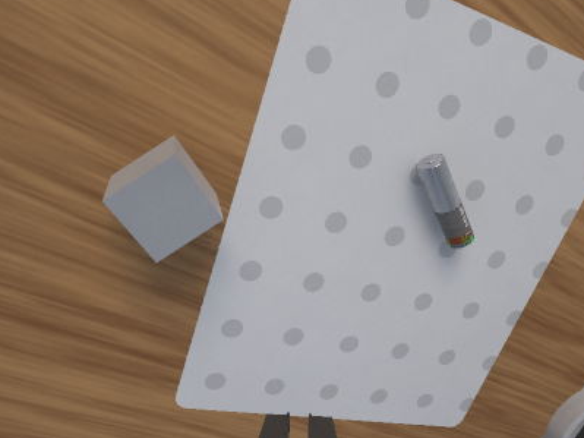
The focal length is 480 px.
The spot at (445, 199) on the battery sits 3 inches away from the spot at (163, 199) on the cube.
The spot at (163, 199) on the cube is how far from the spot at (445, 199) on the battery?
3 inches
